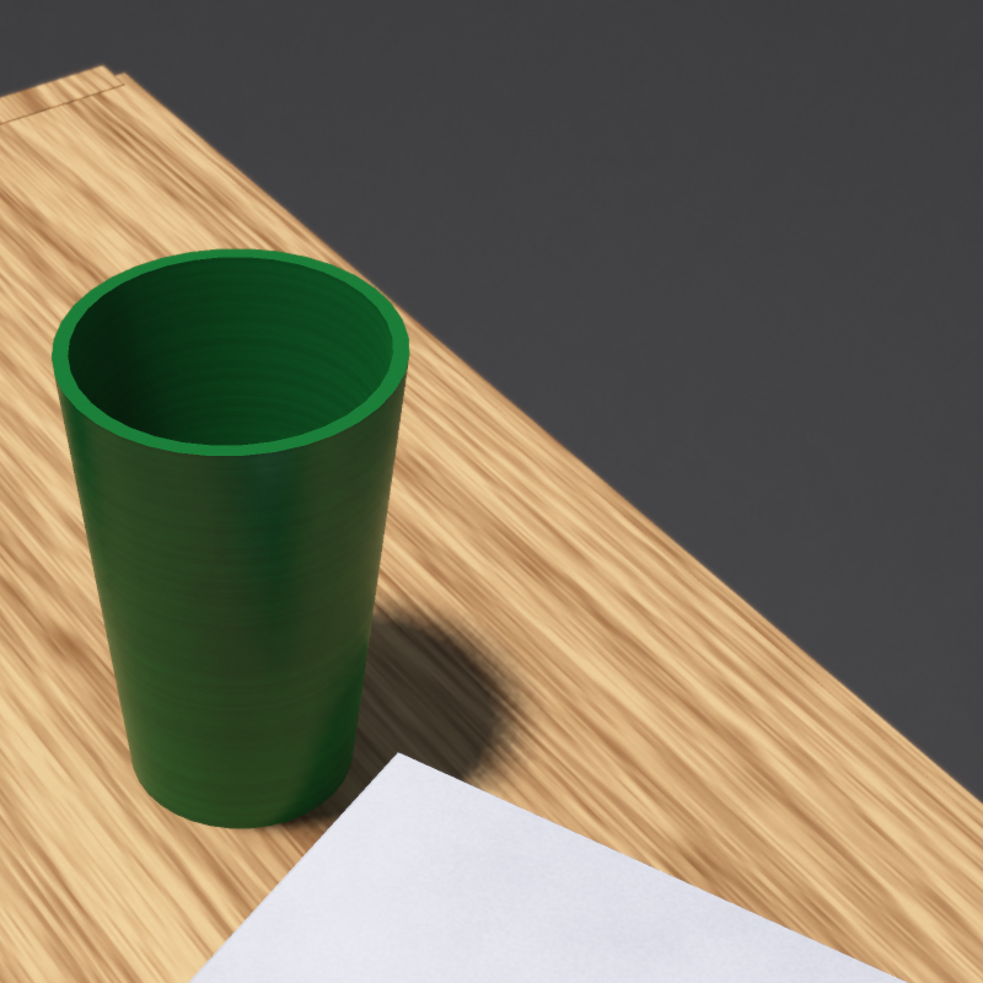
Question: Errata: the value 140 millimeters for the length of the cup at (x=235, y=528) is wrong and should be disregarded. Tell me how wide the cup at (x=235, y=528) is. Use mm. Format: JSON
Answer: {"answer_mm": 56}

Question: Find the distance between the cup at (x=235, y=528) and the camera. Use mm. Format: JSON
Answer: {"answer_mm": 473}

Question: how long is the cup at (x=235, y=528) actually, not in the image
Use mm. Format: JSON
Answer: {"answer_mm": 112}

